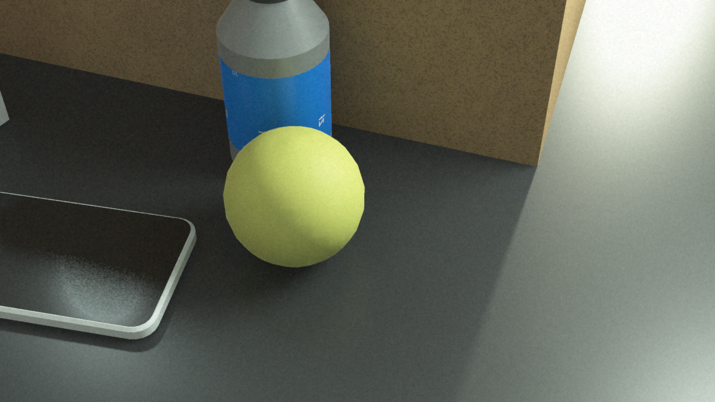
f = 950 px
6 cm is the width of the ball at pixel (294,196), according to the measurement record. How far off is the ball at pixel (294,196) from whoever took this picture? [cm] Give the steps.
Real size ~ 6.0 cm (your figure)
Edges: (223, 196), (363, 196)
Size in the image = 363 - 223 = 140 px
Depth = focal length * real size / size in the image = 950 * 6.0 / 140 = 40.7 cm
